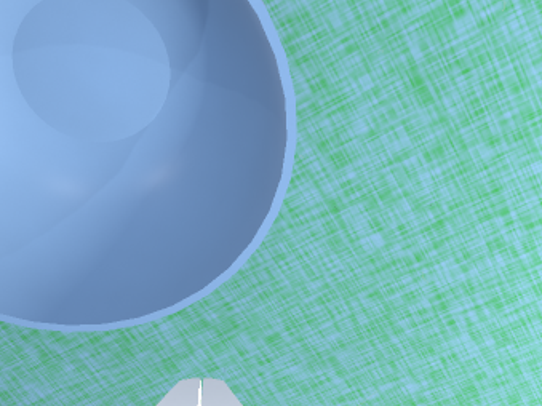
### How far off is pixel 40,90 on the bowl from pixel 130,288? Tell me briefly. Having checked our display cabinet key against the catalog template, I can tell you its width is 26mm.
Somewhere around 84mm.

